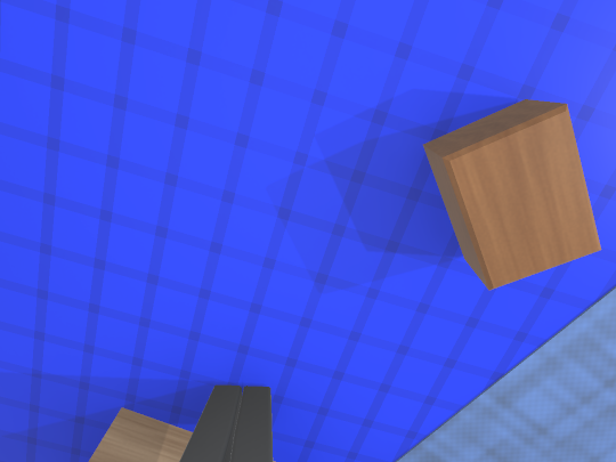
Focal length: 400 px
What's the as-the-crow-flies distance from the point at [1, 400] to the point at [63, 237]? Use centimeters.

7.1 centimetres or so.

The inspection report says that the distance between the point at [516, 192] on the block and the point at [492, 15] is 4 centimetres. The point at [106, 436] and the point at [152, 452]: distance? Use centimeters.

I get 1.5 centimetres.

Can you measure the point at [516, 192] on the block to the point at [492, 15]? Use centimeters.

4 centimetres, going by the figure you gave.

